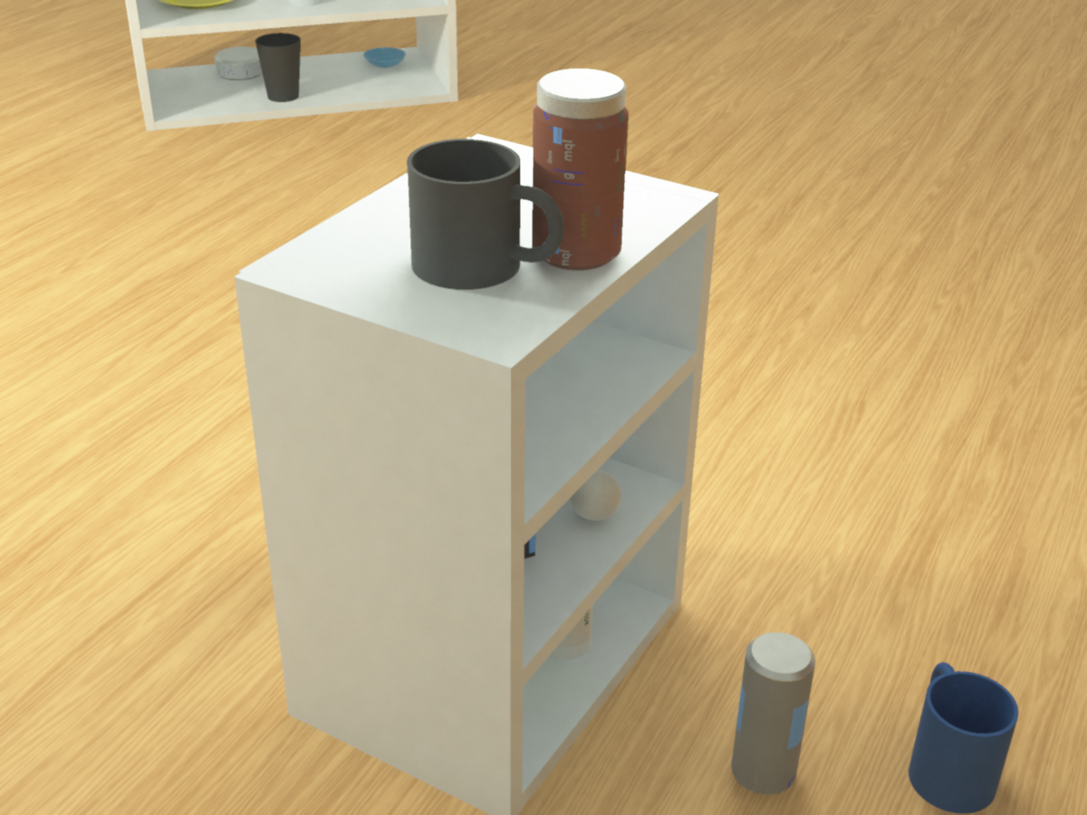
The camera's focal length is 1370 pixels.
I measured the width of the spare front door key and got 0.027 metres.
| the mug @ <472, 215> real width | 0.101 metres. |
